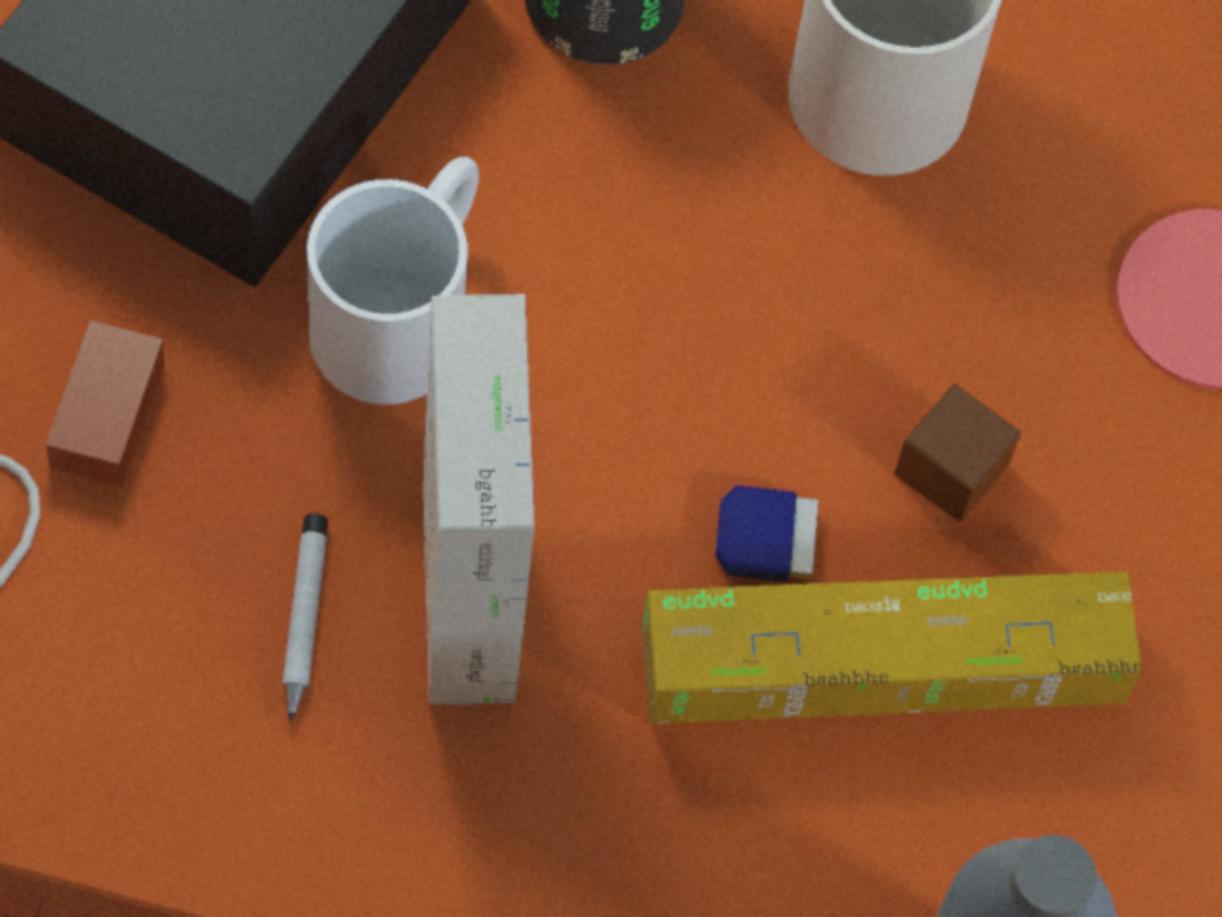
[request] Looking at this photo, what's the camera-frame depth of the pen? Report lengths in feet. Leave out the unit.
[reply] 5.3
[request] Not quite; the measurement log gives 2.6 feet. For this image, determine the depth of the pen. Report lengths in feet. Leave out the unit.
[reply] 2.6
